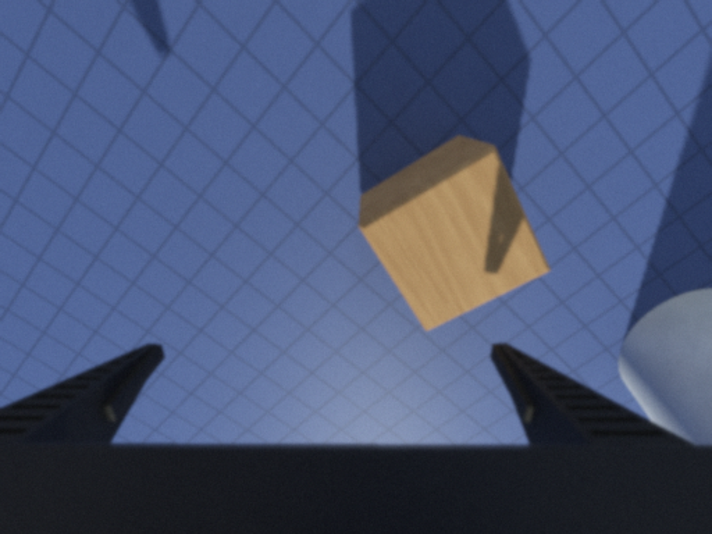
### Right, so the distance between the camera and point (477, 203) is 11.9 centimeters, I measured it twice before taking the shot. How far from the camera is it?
11.9 centimeters

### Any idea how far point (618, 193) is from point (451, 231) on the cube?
around 10 centimeters

